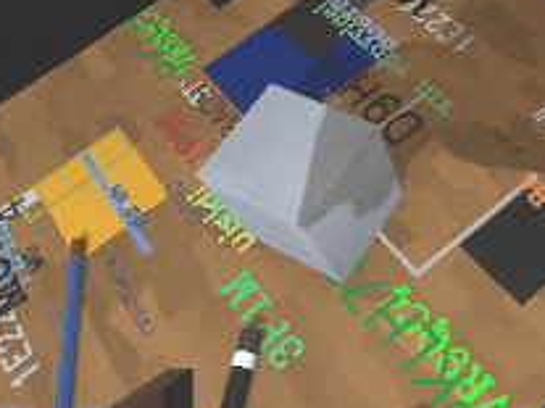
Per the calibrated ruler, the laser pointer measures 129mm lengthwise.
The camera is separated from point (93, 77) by 473mm.
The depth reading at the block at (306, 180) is 283mm.
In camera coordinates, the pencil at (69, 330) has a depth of 361mm.
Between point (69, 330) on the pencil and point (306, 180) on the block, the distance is 158mm.
